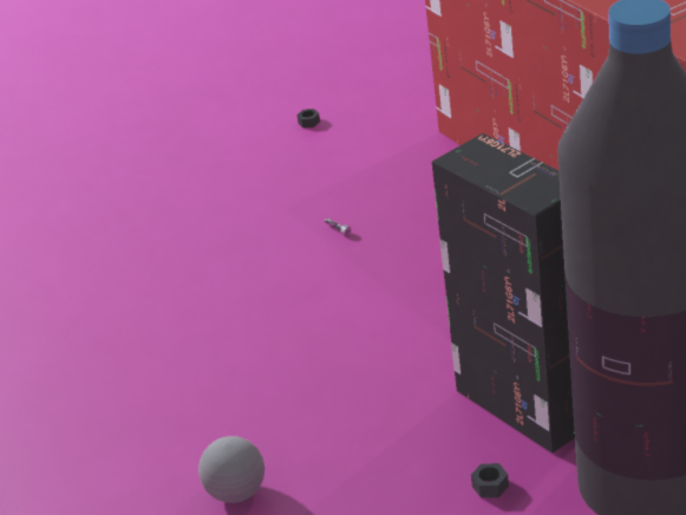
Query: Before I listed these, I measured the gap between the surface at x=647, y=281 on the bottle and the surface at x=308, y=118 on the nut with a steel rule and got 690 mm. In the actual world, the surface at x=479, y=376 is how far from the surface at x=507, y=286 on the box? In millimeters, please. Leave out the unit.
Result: 114
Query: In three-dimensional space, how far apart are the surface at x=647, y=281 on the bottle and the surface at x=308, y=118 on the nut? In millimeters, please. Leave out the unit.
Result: 690
